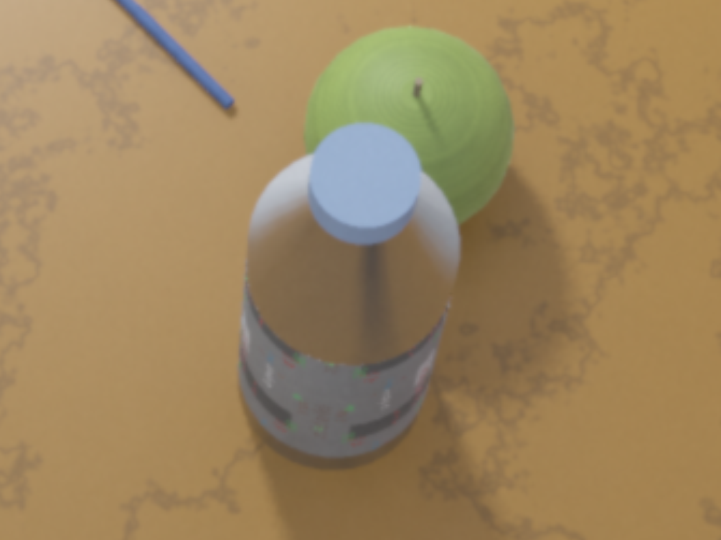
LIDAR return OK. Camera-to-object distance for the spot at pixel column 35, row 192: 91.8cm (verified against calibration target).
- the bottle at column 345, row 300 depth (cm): 78.4
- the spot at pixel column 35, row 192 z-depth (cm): 91.8
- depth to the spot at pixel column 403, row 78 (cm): 87.8
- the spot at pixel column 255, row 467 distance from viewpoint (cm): 89.4
